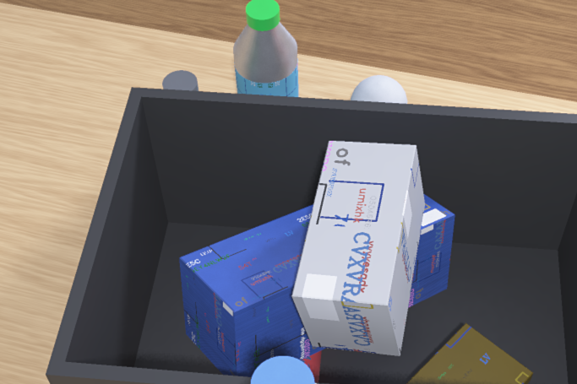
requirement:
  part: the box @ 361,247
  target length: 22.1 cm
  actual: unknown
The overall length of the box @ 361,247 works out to 14.6 cm.
